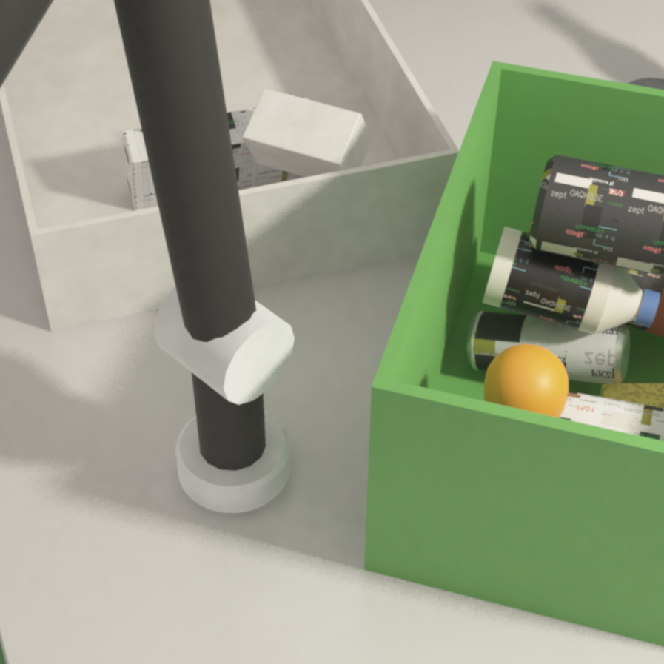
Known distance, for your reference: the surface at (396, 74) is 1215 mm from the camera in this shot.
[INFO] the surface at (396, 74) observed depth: 1215 mm.
